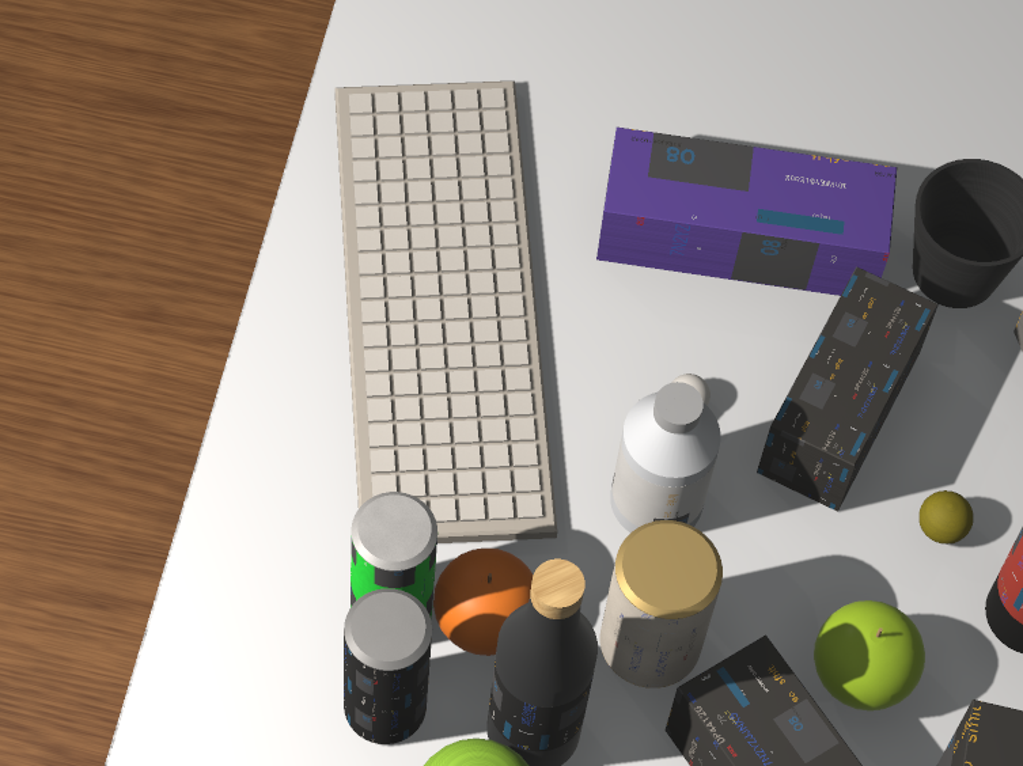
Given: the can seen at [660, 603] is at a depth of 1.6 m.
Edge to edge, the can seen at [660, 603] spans 0.06 m.
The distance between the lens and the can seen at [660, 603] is 1.6 m.
